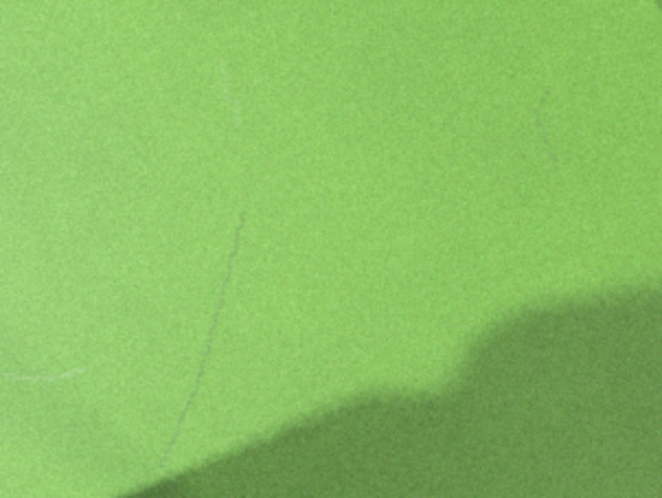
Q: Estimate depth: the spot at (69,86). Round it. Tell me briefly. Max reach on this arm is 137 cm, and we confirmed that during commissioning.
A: 15 cm or so.
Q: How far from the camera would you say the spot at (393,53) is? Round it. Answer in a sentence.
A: It's about 15 cm away.
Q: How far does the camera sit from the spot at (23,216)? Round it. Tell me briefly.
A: Somewhere near 15 cm.
